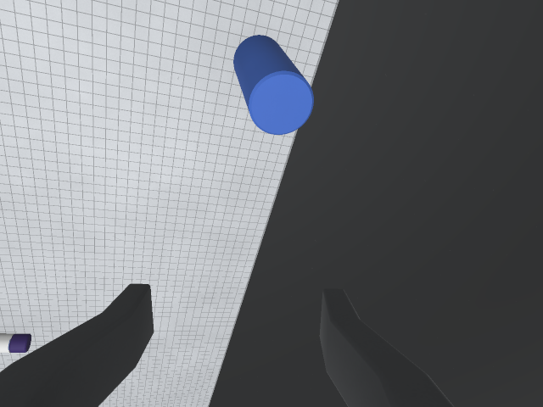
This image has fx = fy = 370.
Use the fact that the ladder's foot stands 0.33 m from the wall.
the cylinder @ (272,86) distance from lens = 0.191 m
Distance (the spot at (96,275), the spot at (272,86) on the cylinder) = 0.266 m
